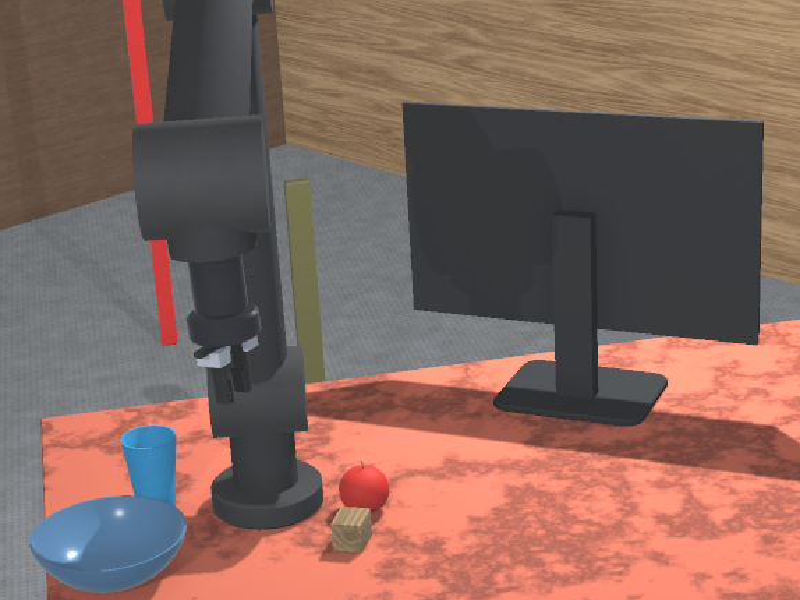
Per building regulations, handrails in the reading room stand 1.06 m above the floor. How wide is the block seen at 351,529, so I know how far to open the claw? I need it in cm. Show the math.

Depth ~ 222.3 cm
Endpoints: (332, 529), (371, 529)
Span in pixels = 371 - 332 = 39 px
Focal length ~ 1810 px
Real span = depth * span in pixels / focal length = 222.3 * 39 / 1810 = 4.8 cm
